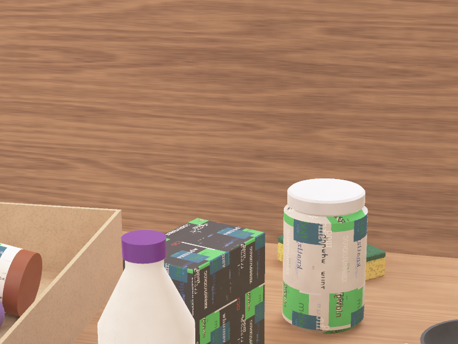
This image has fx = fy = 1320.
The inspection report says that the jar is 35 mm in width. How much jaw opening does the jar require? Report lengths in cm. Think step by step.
Real size ≈ 3.5 cm (as stated)
No estimate is needed, so the answer is 3.5 cm.
